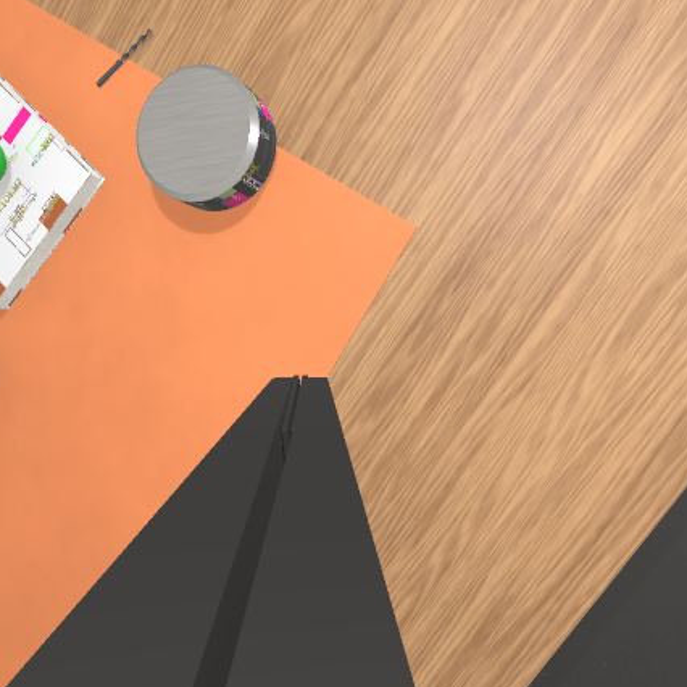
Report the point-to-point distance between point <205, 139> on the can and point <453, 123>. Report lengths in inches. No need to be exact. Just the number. 6
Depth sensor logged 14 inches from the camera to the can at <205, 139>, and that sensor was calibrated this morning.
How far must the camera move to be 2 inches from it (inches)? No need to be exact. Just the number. 12
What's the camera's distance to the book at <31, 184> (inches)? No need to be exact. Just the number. 16
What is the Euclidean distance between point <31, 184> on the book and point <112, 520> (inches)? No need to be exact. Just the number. 10
